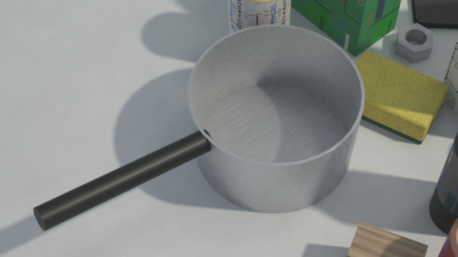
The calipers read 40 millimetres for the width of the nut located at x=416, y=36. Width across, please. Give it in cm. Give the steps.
Real size = 4.0 cm, as given
Answer: 4.0 cm
